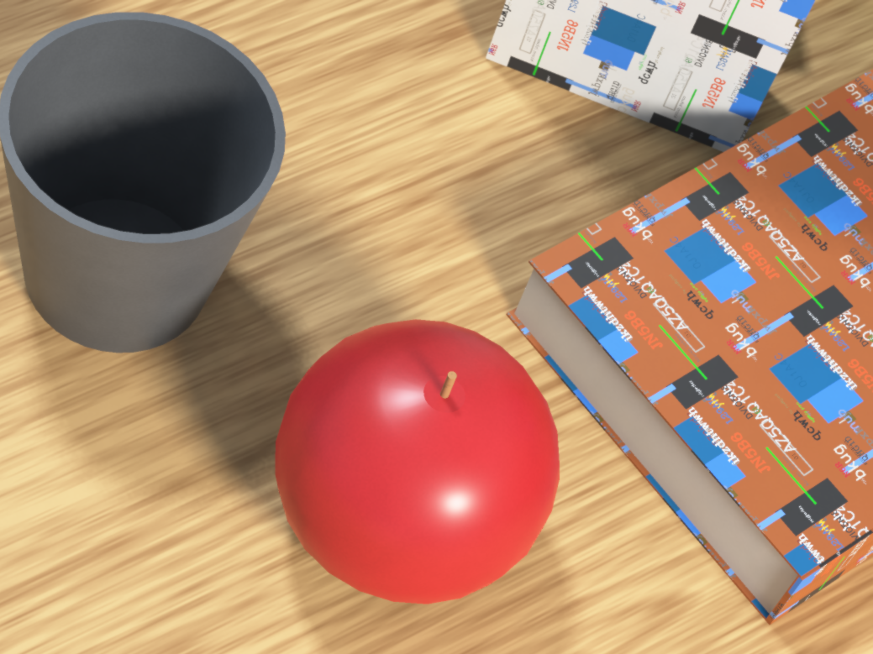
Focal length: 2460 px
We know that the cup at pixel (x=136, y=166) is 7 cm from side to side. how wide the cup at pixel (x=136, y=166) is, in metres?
0.07 metres.

